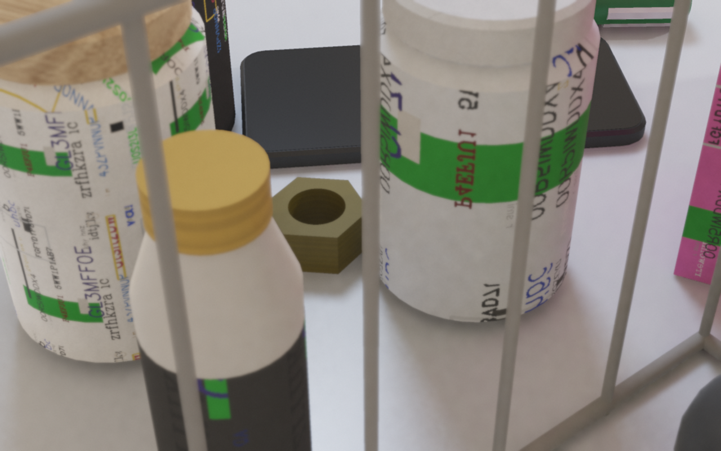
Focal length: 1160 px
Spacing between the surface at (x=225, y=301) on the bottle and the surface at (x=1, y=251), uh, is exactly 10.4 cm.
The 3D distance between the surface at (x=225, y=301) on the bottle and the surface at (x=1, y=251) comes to 10.4 cm.
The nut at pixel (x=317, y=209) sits 35.7 cm from the camera.
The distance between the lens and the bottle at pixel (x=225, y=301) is 22.4 cm.
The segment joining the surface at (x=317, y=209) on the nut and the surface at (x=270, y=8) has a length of 13.8 cm.
